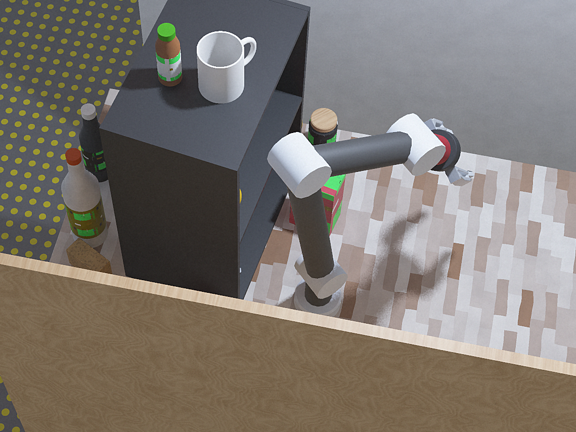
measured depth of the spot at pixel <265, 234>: 2.52 metres
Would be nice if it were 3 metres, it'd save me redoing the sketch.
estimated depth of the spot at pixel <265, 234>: 2.52 metres
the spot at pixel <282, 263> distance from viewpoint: 2.5 metres
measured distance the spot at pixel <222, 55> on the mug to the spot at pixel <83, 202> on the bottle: 0.48 metres
